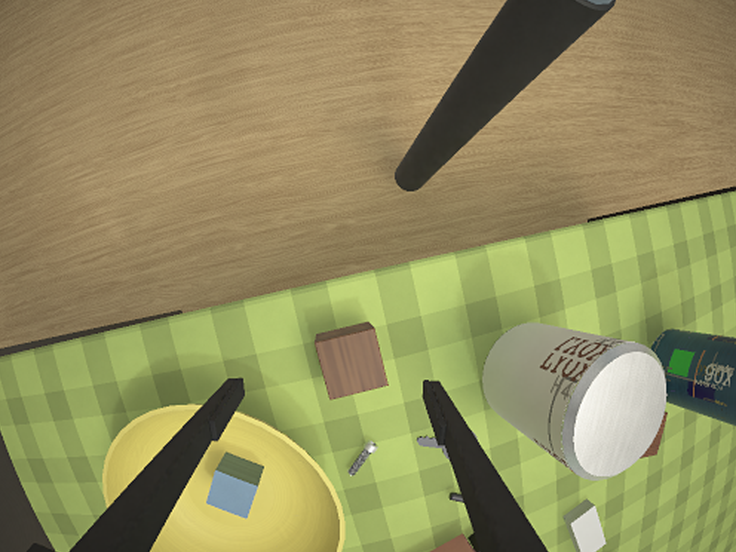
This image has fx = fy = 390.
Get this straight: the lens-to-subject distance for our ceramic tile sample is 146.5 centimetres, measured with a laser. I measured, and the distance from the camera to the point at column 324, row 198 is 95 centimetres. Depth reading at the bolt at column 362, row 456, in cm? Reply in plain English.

The distance between the lens and the bolt at column 362, row 456 is 21.6 centimetres.

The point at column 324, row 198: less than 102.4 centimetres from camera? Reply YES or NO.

YES

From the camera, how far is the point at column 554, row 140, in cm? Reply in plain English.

Measured from the camera, the point at column 554, row 140 is 102 centimetres away.

